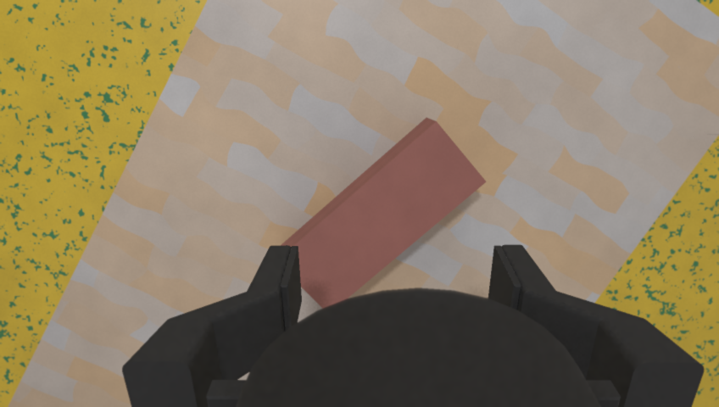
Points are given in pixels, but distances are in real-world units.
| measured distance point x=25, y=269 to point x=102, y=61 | 12.5 cm. |
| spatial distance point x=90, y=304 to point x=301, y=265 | 12.9 cm. |
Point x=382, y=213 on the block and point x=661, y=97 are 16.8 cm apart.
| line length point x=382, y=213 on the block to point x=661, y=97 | 16.8 cm. |
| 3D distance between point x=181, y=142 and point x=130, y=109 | 3.1 cm. |
